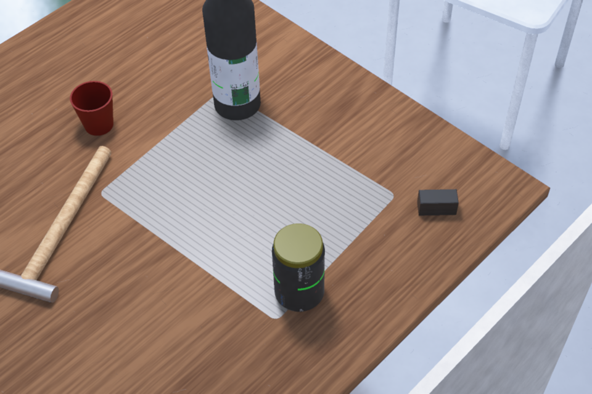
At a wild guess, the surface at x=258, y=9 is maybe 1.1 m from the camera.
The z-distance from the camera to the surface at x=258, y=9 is 1.9 m.
